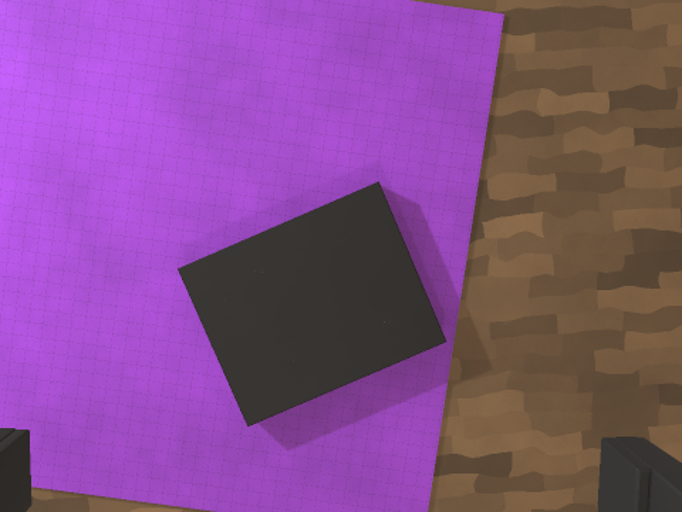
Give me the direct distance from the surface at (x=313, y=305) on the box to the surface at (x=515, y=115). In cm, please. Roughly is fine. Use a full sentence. The surface at (x=313, y=305) on the box and the surface at (x=515, y=115) are 17 cm apart.
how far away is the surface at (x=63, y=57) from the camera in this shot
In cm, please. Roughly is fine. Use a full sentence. The z-distance from the camera to the surface at (x=63, y=57) is 39 cm.
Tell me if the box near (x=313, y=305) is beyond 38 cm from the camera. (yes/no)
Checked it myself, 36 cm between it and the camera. no
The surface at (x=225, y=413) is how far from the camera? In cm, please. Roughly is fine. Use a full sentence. Along the camera's viewing axis, the surface at (x=225, y=413) is 38 cm out.
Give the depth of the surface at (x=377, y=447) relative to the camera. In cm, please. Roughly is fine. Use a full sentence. The scene depth at the surface at (x=377, y=447) is 39 cm.
